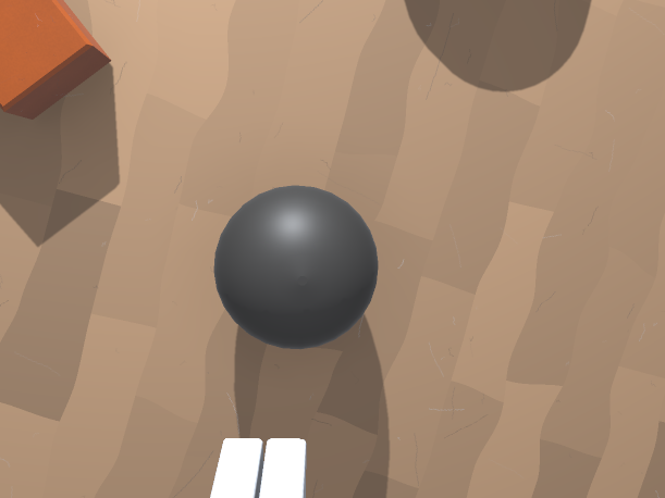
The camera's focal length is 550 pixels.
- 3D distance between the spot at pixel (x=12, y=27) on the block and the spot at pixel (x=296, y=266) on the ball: 14.2 centimeters
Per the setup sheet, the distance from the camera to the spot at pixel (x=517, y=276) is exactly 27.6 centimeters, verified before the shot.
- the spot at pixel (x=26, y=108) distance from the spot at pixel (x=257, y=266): 11.9 centimeters
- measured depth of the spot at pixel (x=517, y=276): 27.6 centimeters
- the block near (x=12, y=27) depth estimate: 20.8 centimeters
